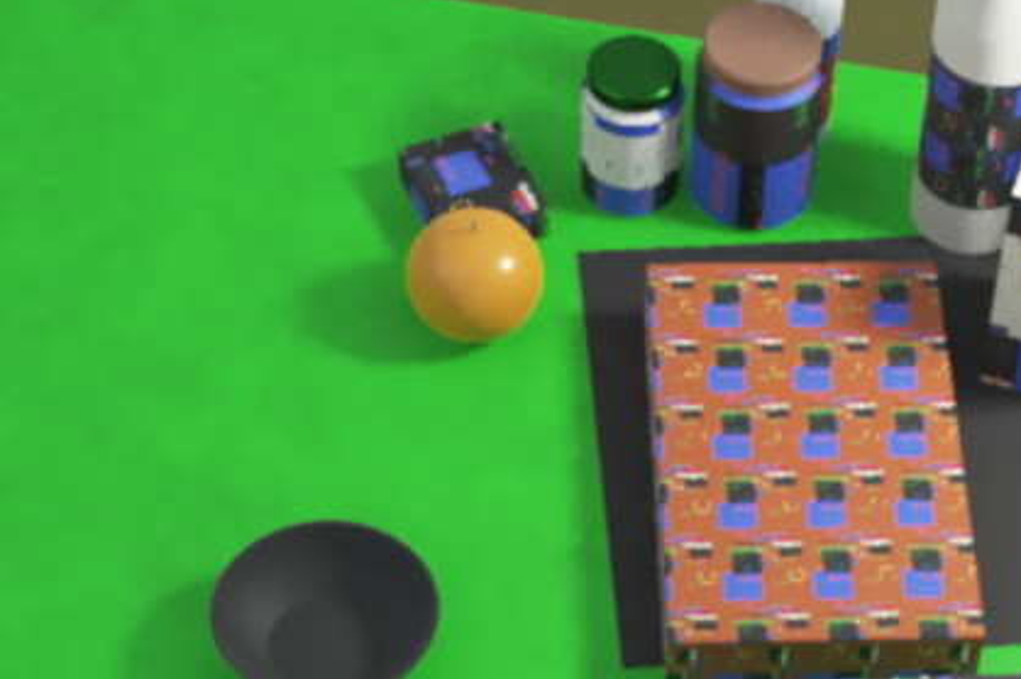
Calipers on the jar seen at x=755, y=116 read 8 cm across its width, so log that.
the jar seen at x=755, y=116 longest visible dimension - 15 cm
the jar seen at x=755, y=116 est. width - 8 cm
